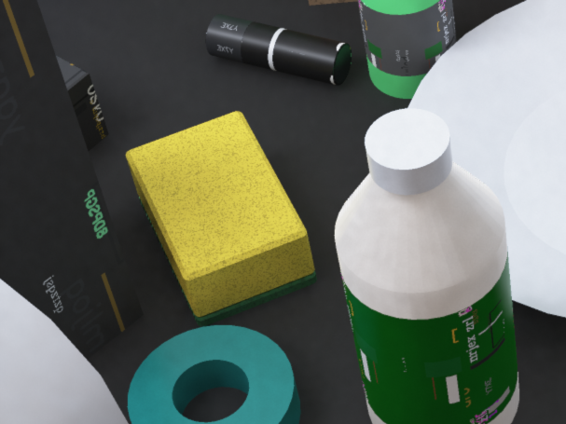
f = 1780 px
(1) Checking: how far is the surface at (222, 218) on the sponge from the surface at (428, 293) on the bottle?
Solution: Around 16.1 centimeters.
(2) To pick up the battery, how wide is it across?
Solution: 2 centimeters or so.
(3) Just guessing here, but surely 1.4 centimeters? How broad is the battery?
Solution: I'd put it at 2 centimeters.
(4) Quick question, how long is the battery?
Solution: About 7.3 centimeters, I think.
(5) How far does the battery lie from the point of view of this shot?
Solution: Somewhere near 86.1 centimeters.
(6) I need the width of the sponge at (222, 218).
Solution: 5.9 centimeters
